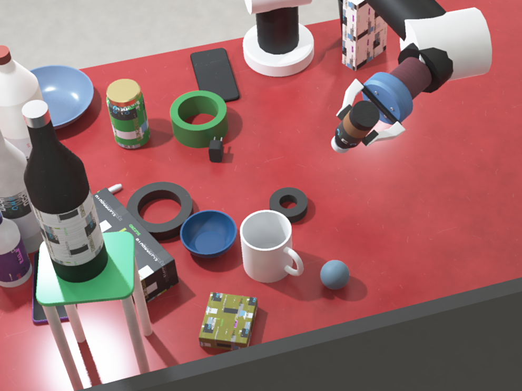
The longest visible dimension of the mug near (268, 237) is 0.12 metres.
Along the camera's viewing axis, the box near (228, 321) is 1.65 metres out.
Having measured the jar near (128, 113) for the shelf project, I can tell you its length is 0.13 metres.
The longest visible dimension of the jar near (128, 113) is 0.13 metres.
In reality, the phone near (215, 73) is 0.07 metres wide.
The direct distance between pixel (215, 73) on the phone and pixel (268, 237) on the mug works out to 0.43 metres.
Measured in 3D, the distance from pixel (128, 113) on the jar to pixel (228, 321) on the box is 0.44 metres.
